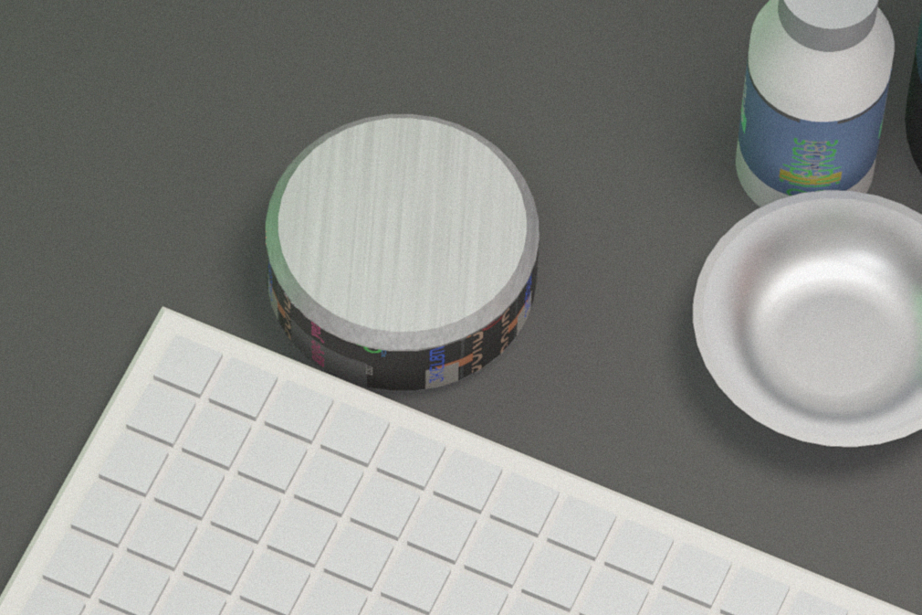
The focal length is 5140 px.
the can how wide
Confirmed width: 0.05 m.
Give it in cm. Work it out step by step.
Real size ~ 5.0 cm, as given
There's nothing to calculate: the width is 5.0 cm.
